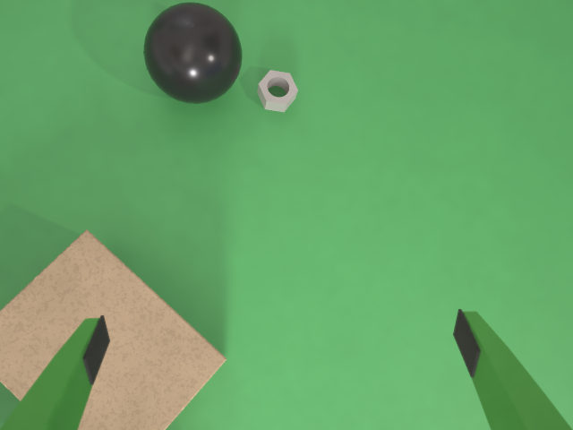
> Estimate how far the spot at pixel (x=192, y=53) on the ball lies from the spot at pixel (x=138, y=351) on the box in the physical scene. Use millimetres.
about 183 mm
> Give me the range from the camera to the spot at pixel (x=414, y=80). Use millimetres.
about 410 mm
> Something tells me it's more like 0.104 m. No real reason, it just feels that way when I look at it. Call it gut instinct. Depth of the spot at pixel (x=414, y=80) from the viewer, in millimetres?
about 410 mm
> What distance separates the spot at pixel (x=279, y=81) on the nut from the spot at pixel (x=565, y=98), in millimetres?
about 239 mm
